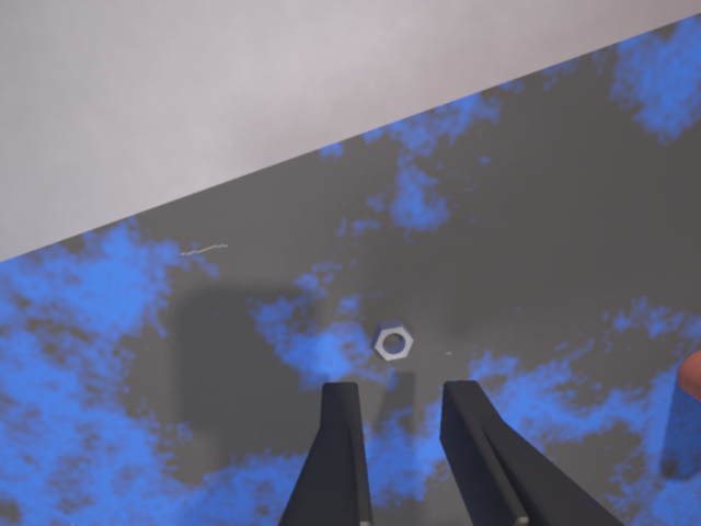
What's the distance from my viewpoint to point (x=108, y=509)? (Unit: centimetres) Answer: Approximately 16.3 centimetres
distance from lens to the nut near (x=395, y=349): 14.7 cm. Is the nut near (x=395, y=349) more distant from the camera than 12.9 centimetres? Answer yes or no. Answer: Yes
